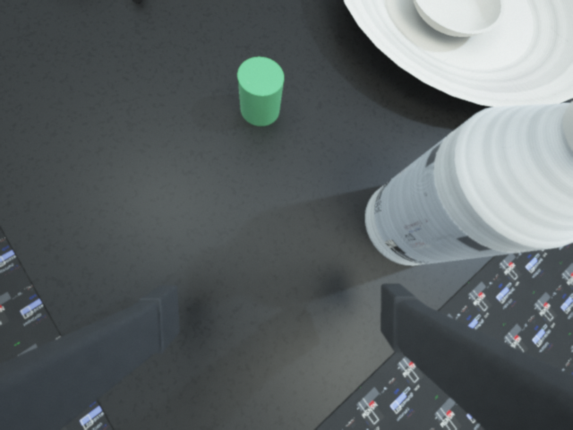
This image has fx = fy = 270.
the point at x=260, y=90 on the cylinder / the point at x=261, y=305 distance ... 13.2 cm
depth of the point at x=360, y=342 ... 16.7 cm
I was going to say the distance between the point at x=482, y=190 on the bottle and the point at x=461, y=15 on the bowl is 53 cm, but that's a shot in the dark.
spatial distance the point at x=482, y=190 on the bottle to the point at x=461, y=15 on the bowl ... 23.4 cm
